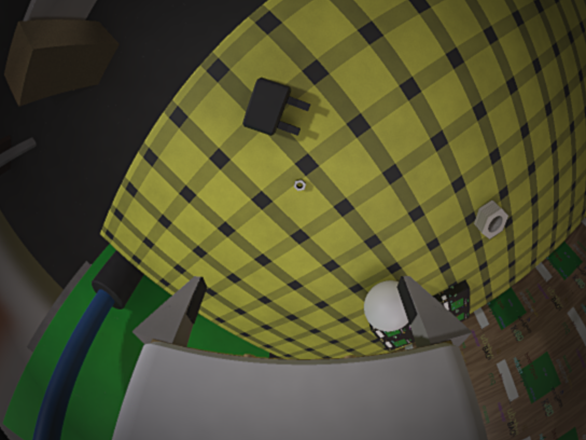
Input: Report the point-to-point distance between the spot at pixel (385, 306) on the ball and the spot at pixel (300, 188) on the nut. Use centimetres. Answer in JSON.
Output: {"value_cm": 16.6}
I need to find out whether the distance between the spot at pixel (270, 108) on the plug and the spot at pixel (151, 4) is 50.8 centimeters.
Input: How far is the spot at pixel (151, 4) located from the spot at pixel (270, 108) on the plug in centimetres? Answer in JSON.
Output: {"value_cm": 127.5}
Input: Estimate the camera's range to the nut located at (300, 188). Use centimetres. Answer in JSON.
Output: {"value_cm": 21.6}
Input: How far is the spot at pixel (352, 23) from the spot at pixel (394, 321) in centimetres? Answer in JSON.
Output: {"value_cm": 30.2}
